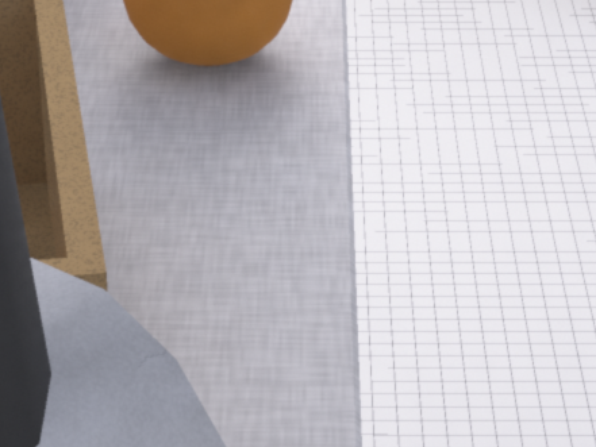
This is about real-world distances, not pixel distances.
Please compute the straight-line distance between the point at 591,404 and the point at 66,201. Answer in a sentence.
That's roughly 118.2 centimetres.
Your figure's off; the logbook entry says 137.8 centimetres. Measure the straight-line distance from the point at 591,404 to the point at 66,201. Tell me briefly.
Straight line: 137.8 centimetres.
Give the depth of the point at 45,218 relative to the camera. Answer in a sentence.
It's 83.8 centimetres away.
